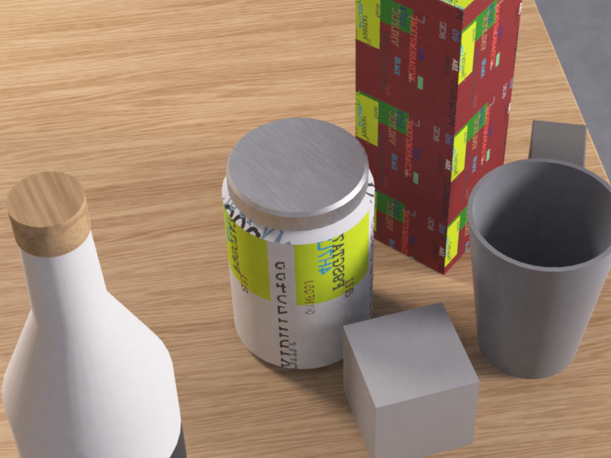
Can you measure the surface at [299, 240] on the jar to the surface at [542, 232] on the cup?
Approx. 16.8 centimetres
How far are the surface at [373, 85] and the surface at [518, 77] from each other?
Approx. 23.9 centimetres
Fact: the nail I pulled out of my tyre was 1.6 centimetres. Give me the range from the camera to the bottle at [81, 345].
Approx. 56.1 centimetres
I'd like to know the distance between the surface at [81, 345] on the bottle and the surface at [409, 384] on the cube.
Approx. 24.9 centimetres
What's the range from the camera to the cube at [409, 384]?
Approx. 75.6 centimetres
